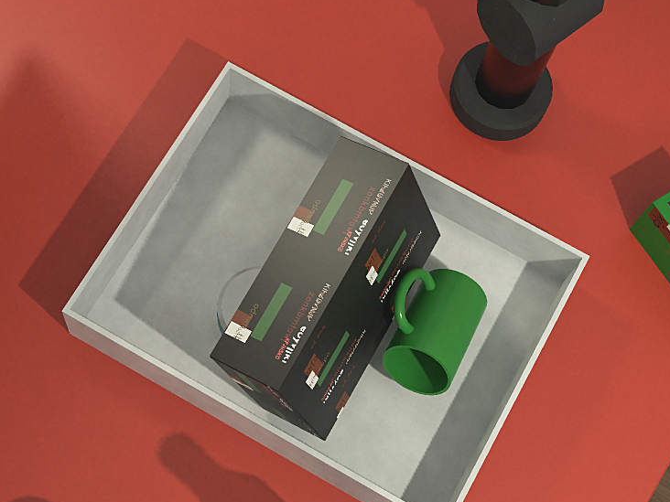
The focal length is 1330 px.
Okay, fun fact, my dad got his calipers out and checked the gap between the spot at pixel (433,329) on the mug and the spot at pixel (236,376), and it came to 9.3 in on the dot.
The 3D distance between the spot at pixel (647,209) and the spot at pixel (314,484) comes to 20.4 in.
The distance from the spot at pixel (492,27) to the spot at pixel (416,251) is 10.6 in.
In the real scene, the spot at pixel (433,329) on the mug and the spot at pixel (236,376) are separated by 9.3 in, point to point.
